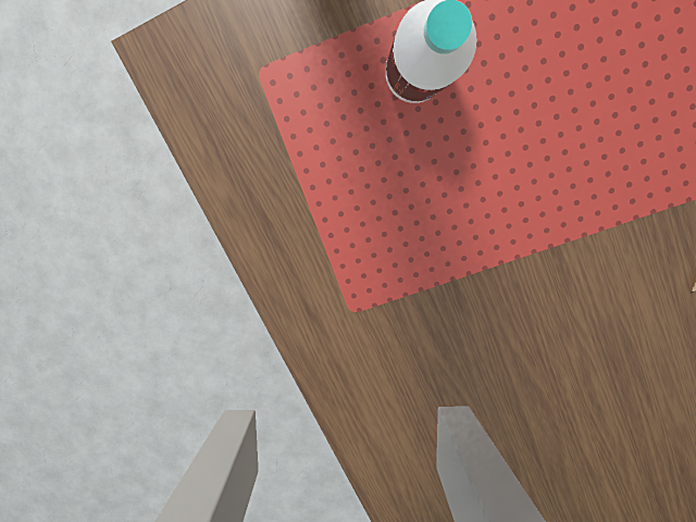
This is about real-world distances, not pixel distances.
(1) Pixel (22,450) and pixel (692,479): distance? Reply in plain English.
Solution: roughly 164 centimetres
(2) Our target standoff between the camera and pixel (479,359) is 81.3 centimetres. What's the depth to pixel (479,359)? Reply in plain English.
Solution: Pixel (479,359) sits about 51.9 centimetres away.
